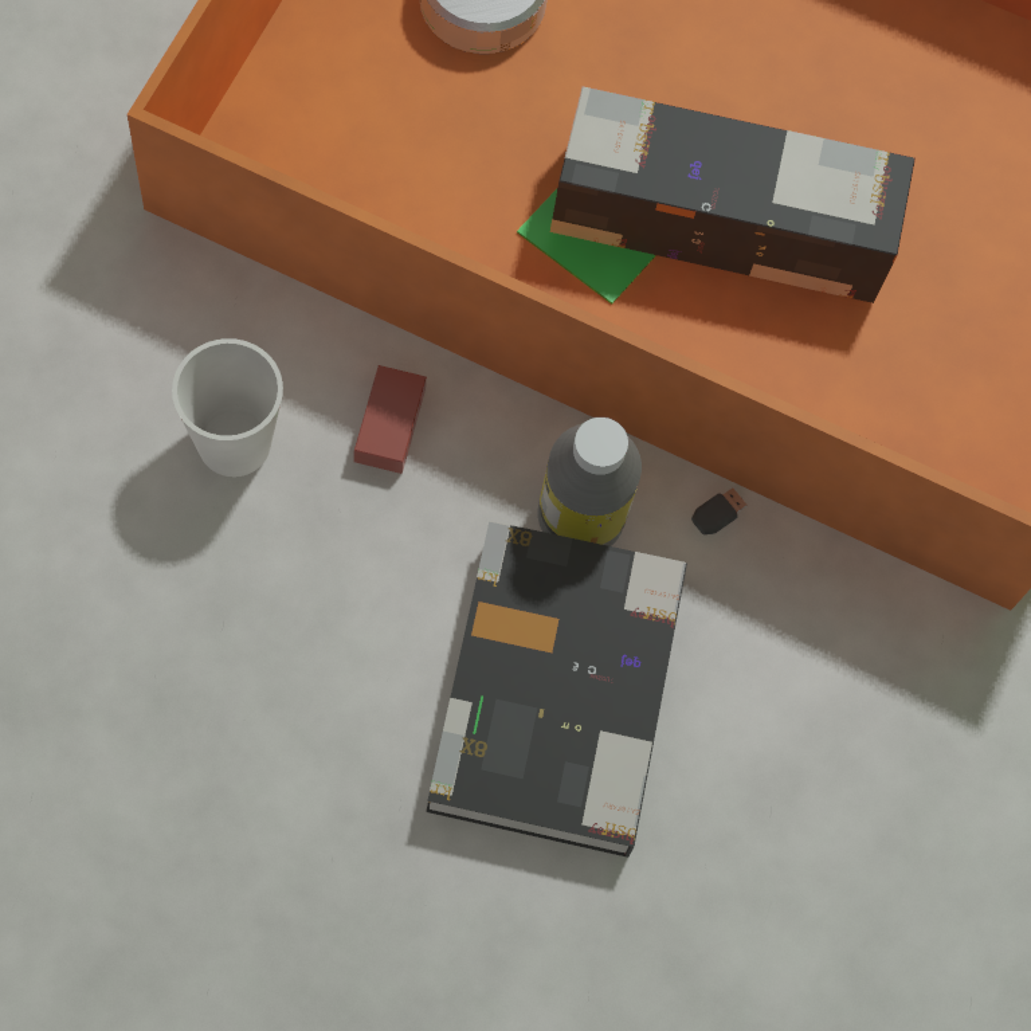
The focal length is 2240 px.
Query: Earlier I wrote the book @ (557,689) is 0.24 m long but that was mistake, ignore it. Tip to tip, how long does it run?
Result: Looks like 0.18 m.
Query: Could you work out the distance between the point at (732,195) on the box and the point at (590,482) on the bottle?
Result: I get 0.22 m.
